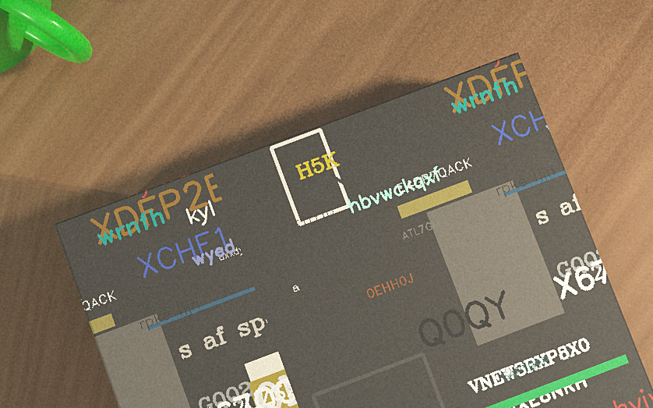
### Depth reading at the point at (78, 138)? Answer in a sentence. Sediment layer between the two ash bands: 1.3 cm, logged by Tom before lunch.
The depth is 75.9 cm.

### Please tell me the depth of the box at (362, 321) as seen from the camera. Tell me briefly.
Estimated at 67.9 cm.

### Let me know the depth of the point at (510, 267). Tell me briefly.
Somewhere near 68 cm.

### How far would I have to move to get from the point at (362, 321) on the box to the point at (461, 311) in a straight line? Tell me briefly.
approx 4.1 cm

